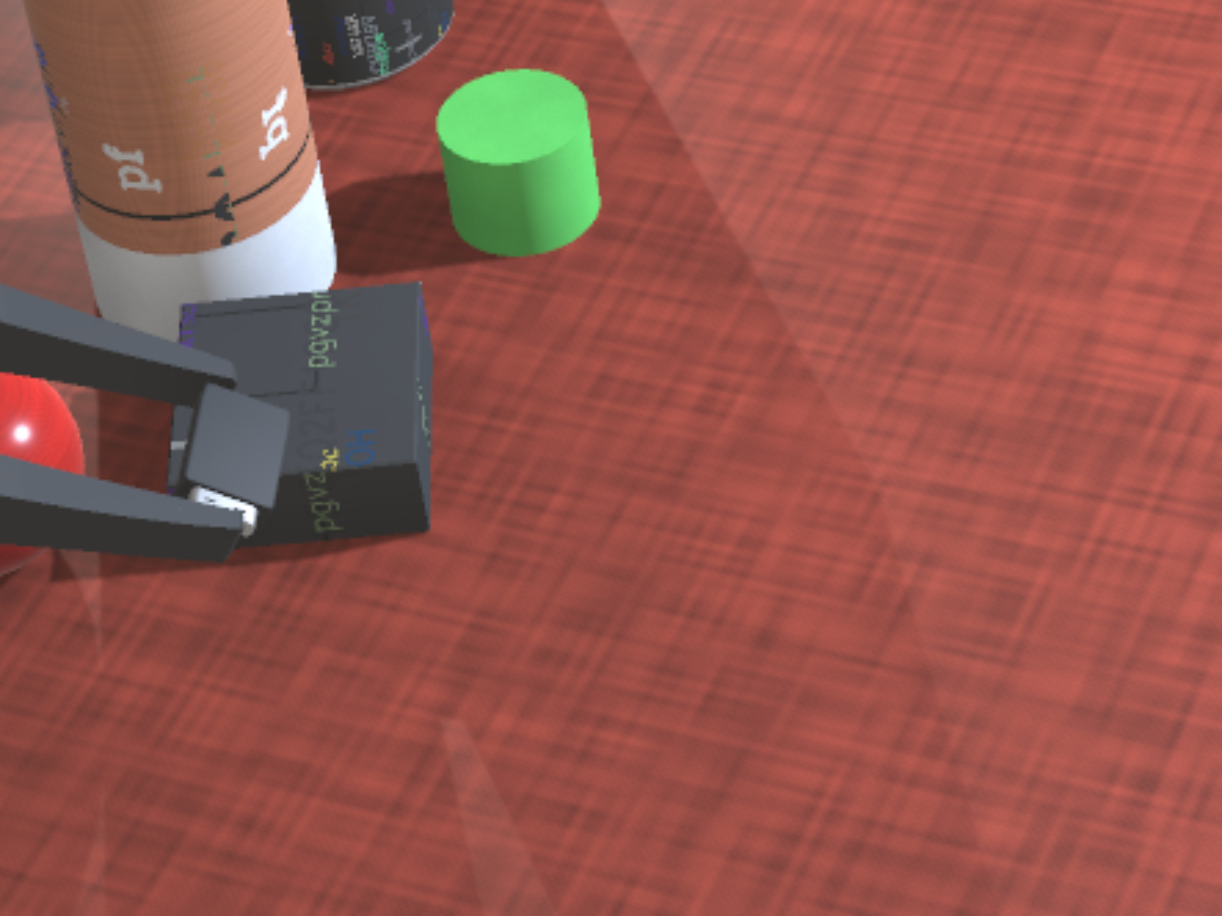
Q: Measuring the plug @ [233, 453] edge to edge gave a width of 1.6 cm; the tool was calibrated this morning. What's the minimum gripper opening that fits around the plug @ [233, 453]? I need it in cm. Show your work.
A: Actual size = 1.6 cm (from the question)
No estimate is needed, so the answer is 1.6 cm.
